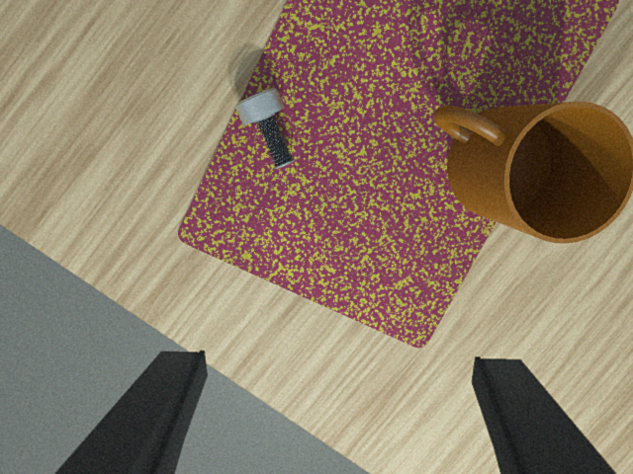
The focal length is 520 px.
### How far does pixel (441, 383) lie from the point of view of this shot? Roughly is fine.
about 17 inches

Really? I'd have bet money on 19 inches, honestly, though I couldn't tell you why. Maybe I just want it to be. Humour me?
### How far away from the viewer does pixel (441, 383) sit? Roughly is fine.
about 17 inches

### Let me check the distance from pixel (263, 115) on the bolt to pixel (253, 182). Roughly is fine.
about 2 inches

